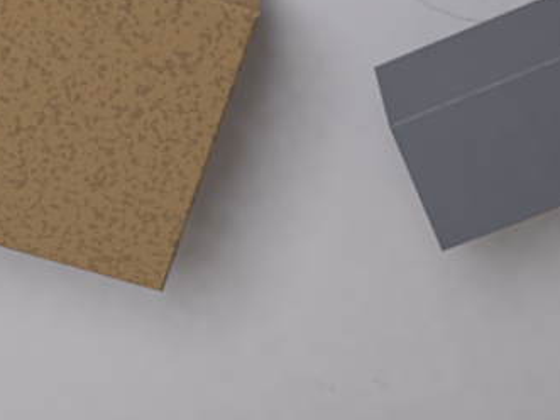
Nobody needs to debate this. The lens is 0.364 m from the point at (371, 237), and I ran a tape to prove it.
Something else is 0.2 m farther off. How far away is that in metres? 0.564 m
